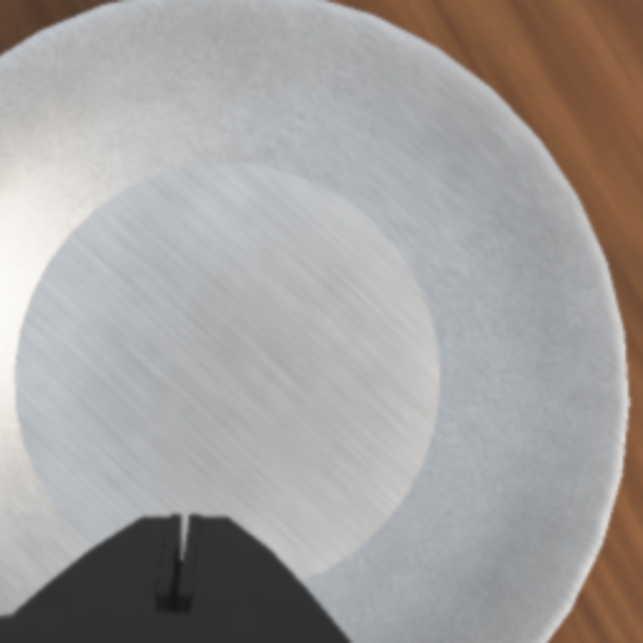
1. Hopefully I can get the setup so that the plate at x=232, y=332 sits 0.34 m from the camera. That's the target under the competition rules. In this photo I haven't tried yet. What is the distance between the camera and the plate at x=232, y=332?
0.271 m
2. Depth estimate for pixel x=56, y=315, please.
0.269 m
